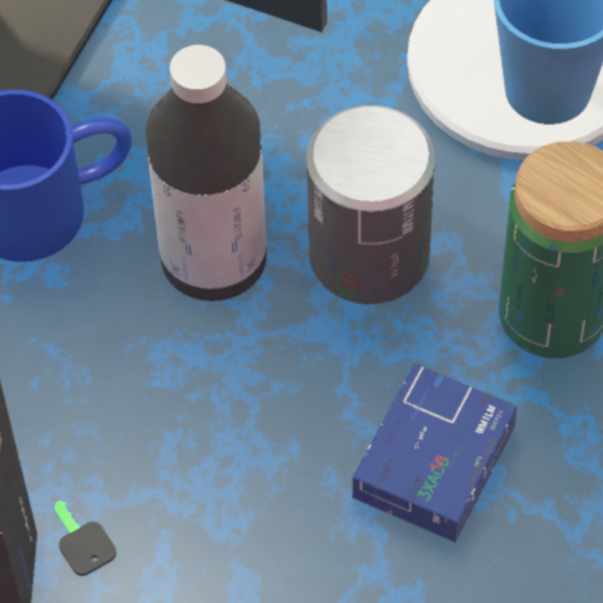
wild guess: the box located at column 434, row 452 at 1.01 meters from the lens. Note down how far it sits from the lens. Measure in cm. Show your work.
Real size ≈ 6.8 cm
Endpoints: (381, 425), (487, 479)
Apparent size = √((487 - 381)² + (479 - 425)²) = 119 px
Focal length ≈ 2430 px
Distance = focal length · real size / apparent size = 2430 · 6.8 / 119 = 138.9 cm
